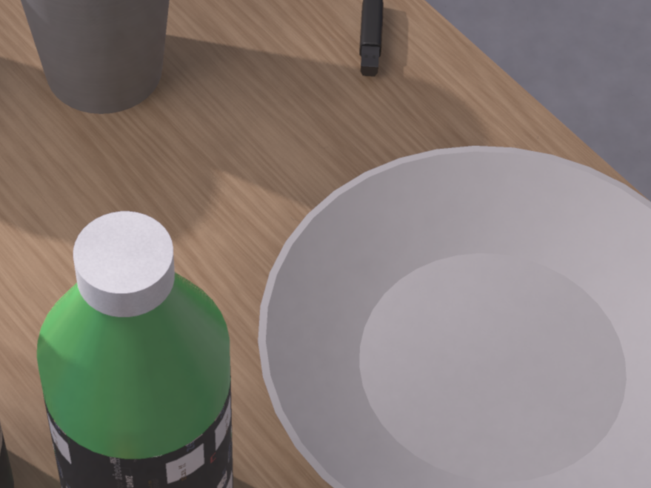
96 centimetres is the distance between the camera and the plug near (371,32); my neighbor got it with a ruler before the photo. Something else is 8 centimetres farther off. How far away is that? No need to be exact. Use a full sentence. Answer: That would be 104 centimetres.
